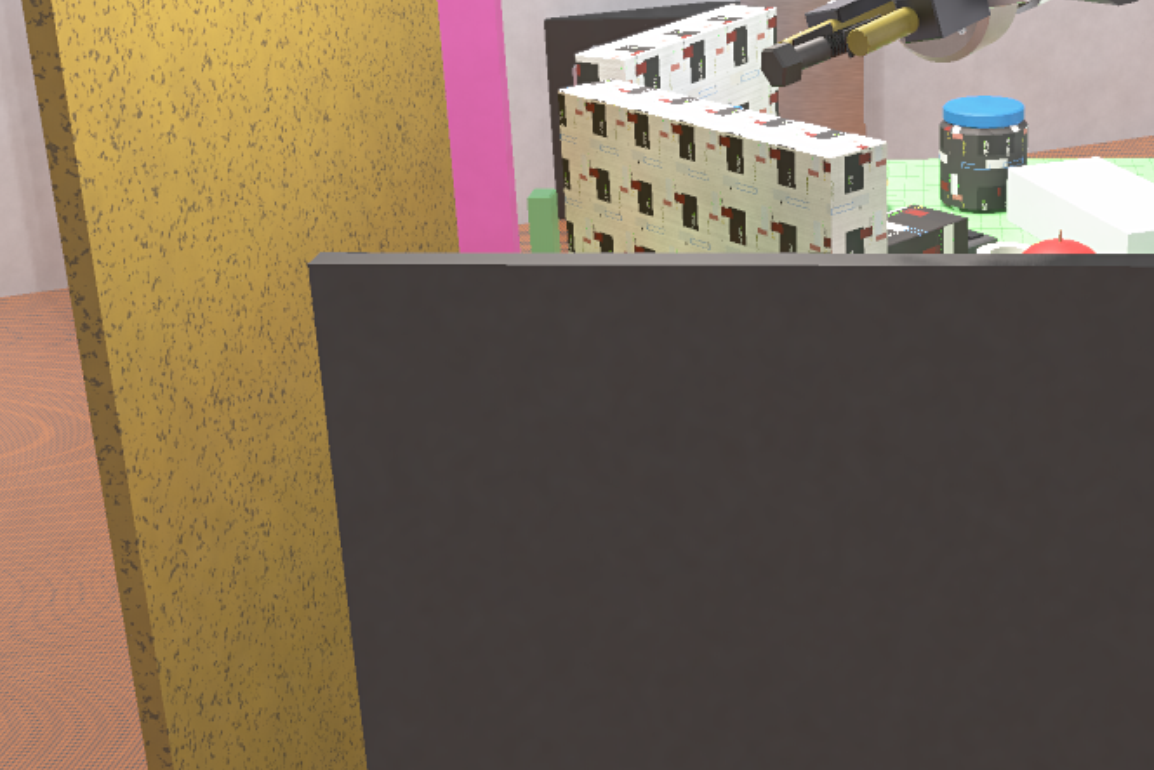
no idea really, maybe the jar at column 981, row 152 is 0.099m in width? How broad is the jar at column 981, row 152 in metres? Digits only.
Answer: 0.083
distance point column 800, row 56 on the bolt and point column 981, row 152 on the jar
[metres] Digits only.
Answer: 0.881
